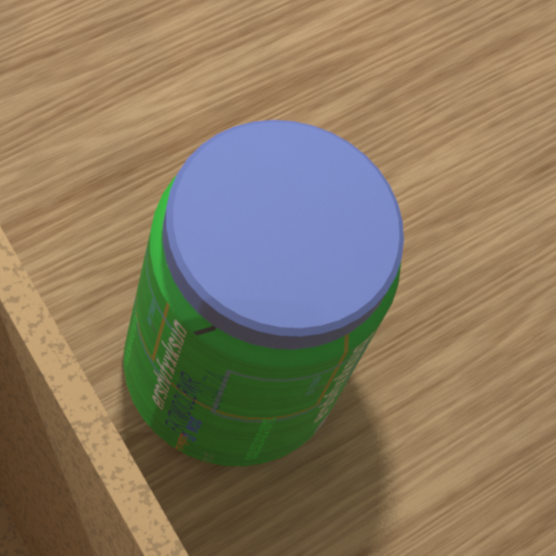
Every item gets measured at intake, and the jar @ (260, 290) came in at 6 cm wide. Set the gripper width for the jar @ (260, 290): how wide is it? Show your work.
Real size = 6.0 cm (your figure)
There's nothing to calculate: the width is 6.0 cm.
